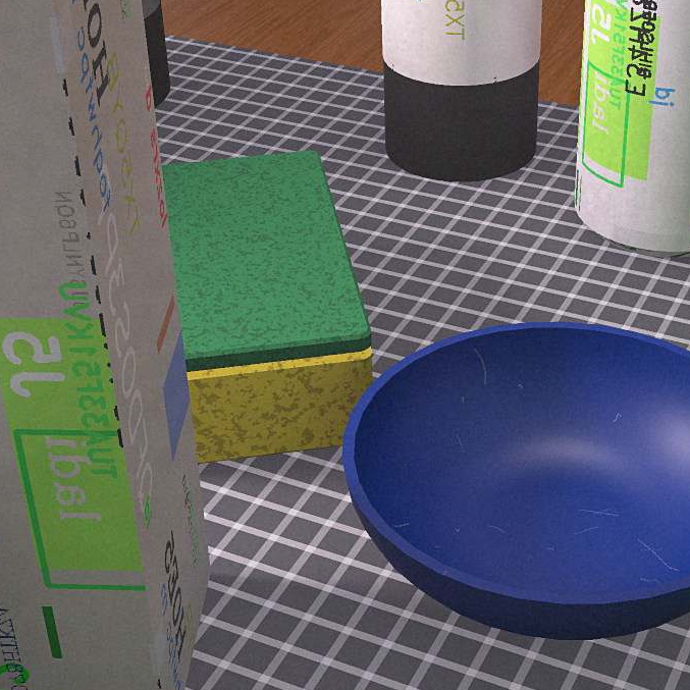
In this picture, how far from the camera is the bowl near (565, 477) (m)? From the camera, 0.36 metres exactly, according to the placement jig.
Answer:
0.36 metres.
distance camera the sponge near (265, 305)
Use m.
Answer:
0.372 metres.
